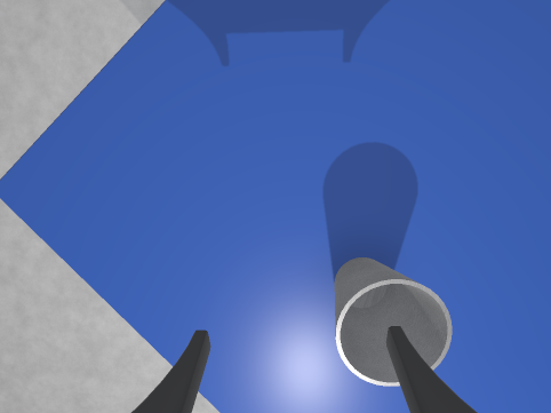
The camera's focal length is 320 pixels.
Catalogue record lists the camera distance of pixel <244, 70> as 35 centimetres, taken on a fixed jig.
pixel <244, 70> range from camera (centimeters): 35
